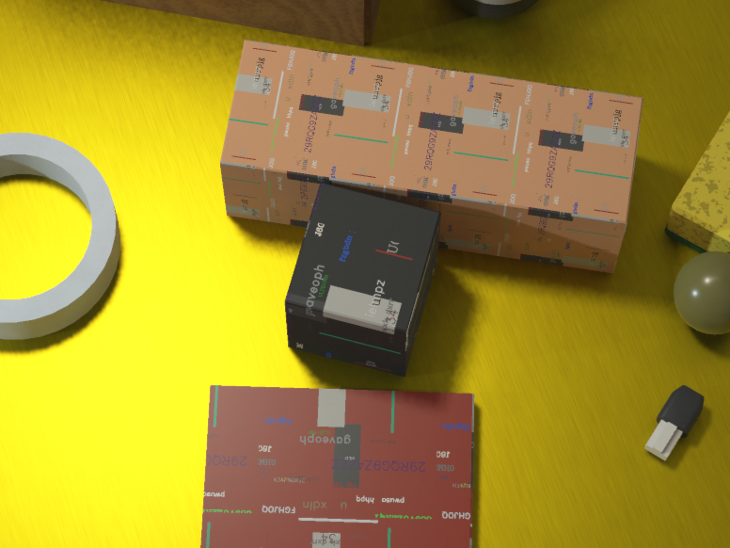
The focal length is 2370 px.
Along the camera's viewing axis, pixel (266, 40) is 121 cm out.
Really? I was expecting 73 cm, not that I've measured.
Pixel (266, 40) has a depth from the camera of 121 cm.
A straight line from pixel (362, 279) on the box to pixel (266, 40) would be 17 cm long.
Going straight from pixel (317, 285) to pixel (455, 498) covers 12 cm.
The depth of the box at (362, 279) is 109 cm.
